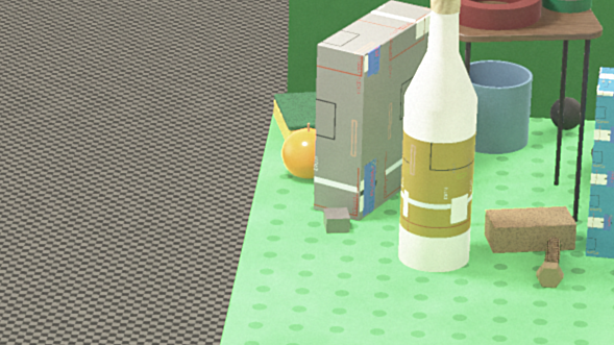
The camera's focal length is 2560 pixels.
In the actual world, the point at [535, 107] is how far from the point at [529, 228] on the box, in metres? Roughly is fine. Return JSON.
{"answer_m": 0.7}
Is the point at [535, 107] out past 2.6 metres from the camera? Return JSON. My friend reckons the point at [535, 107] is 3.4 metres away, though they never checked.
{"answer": true}
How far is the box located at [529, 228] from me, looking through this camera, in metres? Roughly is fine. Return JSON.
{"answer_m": 2.8}
